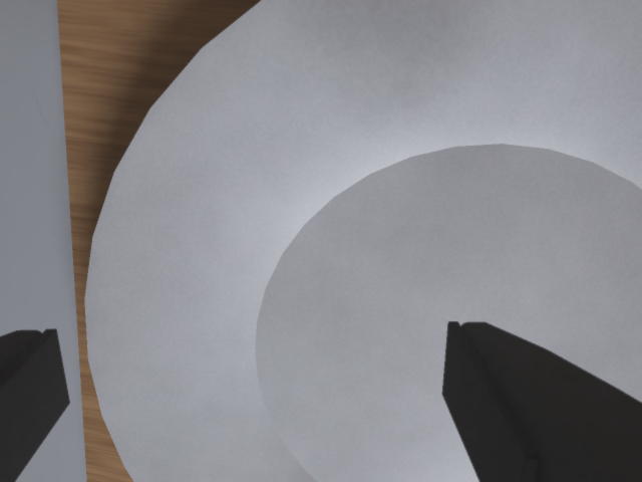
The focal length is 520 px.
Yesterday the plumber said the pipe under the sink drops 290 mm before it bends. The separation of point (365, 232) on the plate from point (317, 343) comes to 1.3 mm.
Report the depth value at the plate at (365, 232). 151 mm.
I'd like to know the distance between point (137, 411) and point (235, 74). 112 mm.
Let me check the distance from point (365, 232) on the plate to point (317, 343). That 1.3 mm doesn't fit this picture. I'd estimate 40 mm.
